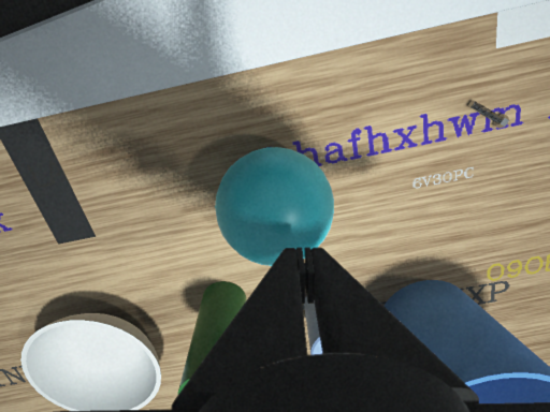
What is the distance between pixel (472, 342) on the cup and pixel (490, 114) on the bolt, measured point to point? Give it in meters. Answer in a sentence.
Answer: I'd say 0.118 metres.
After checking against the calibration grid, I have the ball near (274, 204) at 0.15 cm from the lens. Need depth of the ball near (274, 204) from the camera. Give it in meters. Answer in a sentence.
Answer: About 0.15 metres, going by the photo. Is 0.15 cm a typo?
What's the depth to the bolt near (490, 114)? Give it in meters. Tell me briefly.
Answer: 0.186 metres or so.
